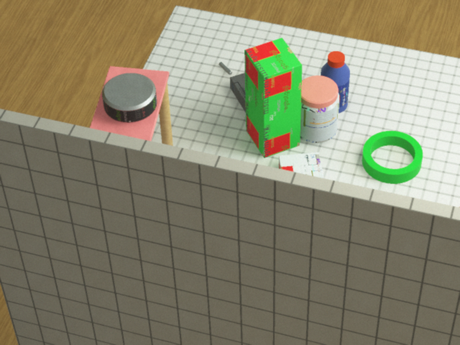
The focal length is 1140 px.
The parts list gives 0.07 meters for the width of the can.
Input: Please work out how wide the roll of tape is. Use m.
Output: 0.08
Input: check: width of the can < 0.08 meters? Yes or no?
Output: Yes.
